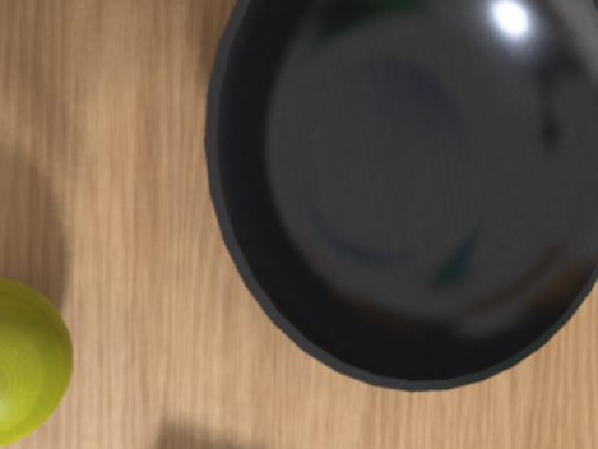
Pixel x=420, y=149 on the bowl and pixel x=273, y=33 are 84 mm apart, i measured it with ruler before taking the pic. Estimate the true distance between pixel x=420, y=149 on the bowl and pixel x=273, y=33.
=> 84 mm
